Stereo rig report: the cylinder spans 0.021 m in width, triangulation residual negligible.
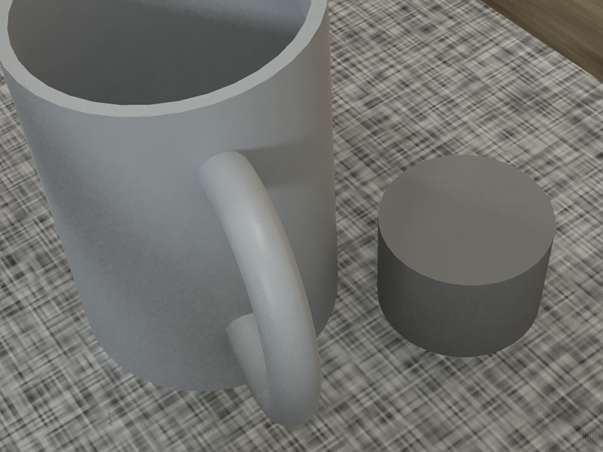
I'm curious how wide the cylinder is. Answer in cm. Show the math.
Physical span = 2.1 cm, as given
No estimate is needed, so the answer is 2.1 cm.
